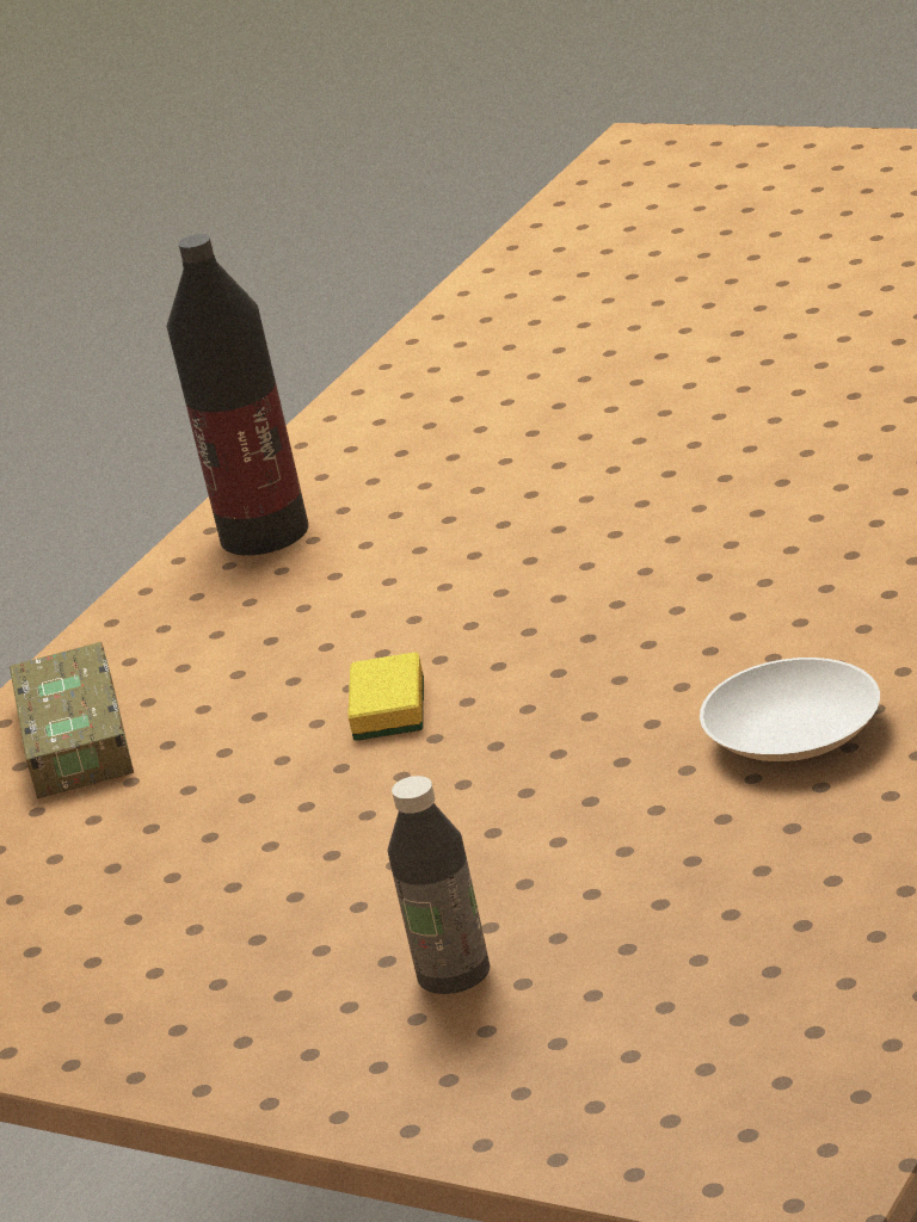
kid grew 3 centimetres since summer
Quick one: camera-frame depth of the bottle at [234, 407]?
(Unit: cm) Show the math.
True size: about 8.5 cm
Opposite edges: (187, 404), (275, 383)
Apparent size = sqrt((275 - 187)^2 + (404 - 383)^2) = 90 px
Focal length: about 3300 px
Depth = focal length * true size / apparent size = 3300 * 8.5 / 90 = 311.7 cm
